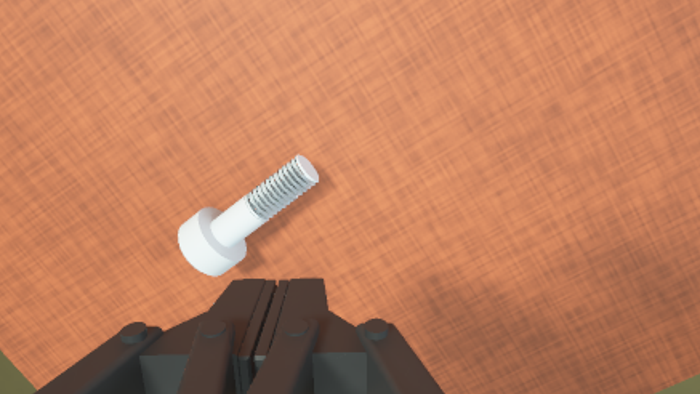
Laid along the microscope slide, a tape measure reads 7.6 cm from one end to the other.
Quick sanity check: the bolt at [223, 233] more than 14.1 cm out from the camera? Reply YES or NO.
YES

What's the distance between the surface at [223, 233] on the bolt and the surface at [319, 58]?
approx. 9.1 cm

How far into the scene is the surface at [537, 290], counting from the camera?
approx. 23.8 cm

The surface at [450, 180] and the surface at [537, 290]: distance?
approx. 7.5 cm

